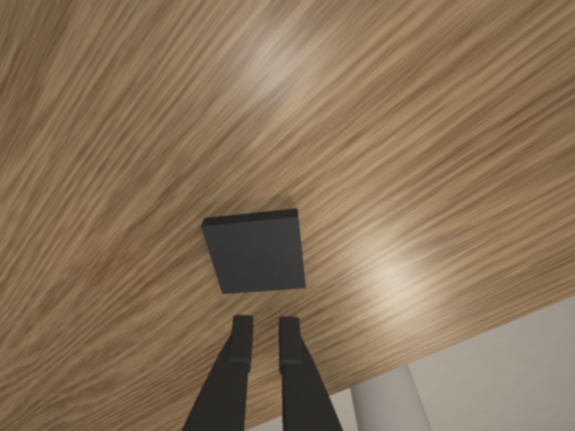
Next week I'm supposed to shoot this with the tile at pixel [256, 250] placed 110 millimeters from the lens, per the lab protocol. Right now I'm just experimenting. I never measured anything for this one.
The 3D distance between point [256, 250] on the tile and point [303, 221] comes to 34 millimeters.
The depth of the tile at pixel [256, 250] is 188 millimeters.
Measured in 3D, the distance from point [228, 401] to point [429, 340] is 220 millimeters.
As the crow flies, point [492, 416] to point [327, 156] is 2101 millimeters.
